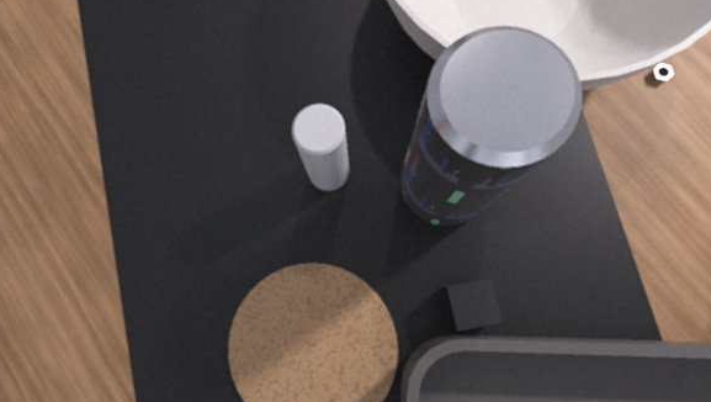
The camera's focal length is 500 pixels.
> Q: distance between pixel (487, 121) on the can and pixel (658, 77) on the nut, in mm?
200 millimeters
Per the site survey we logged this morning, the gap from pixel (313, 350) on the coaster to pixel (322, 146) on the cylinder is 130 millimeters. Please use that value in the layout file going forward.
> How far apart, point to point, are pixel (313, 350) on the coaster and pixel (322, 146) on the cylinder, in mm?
130 millimeters
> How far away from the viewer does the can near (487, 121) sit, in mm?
184 millimeters
